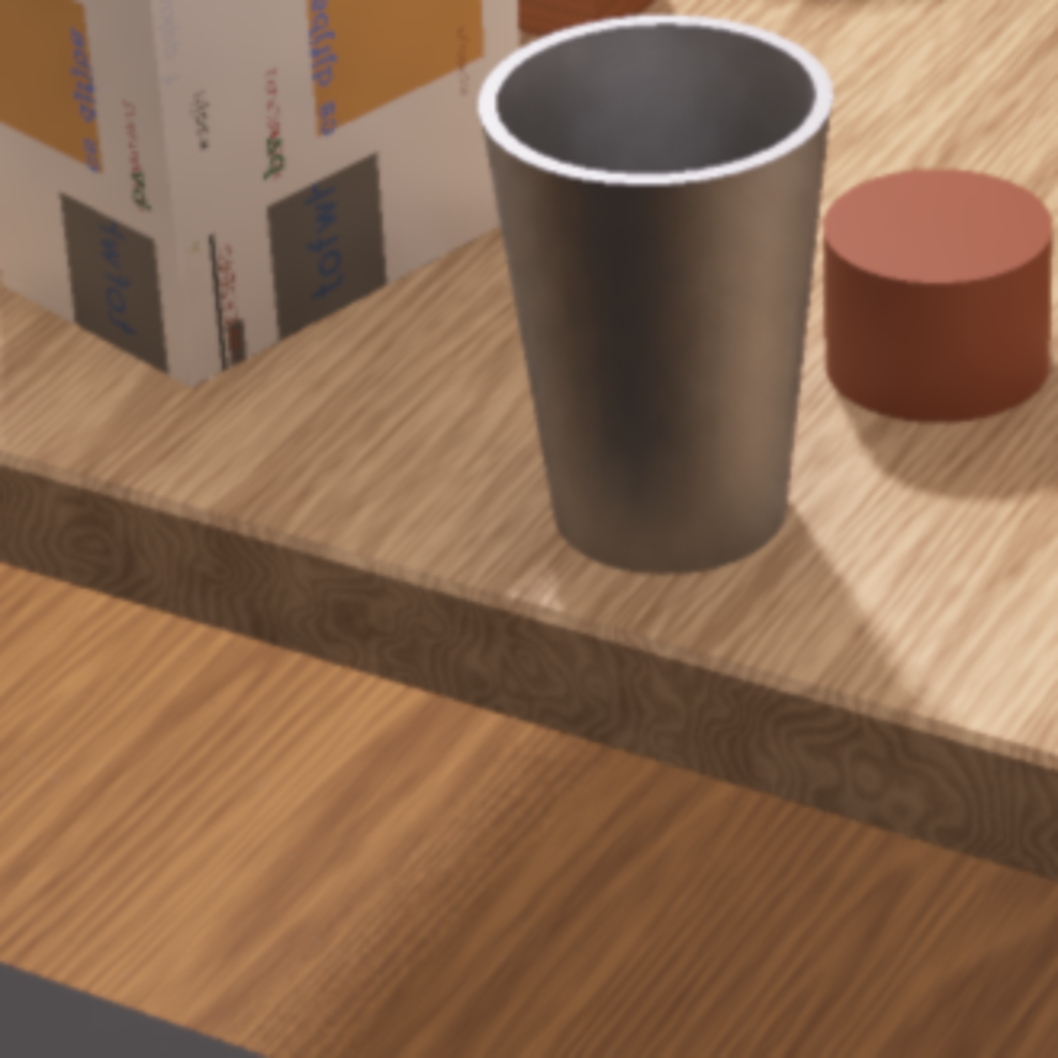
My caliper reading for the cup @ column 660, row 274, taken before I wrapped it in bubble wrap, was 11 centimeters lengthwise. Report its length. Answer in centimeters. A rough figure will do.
The span of the cup @ column 660, row 274 along its longest direction is 11 centimeters.
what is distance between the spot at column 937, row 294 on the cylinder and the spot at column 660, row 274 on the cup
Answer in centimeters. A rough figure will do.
In the real scene, the spot at column 937, row 294 on the cylinder and the spot at column 660, row 274 on the cup are separated by 9 centimeters, point to point.
